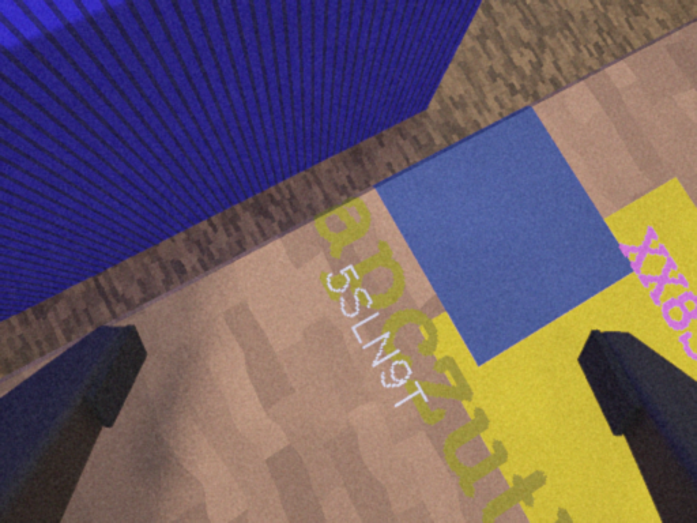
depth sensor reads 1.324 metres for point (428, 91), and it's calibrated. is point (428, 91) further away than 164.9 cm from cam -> No
